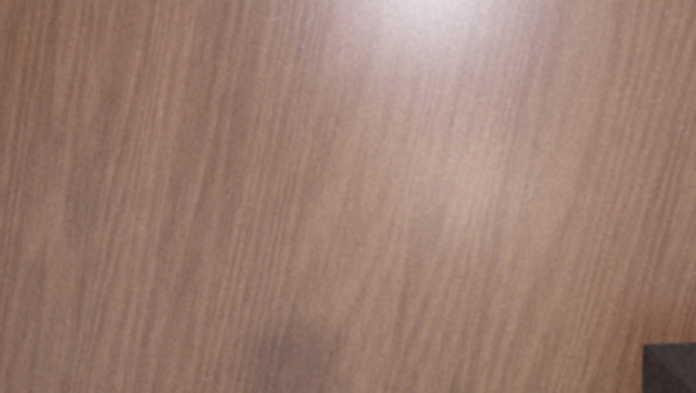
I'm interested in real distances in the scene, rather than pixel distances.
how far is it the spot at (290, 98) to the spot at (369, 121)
I'd say 40 mm.

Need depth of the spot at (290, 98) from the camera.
Roughly 270 mm.

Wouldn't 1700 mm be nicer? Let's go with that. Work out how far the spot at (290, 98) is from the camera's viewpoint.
270 mm or so.

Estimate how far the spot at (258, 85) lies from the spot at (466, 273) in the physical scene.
My estimate is 139 mm.

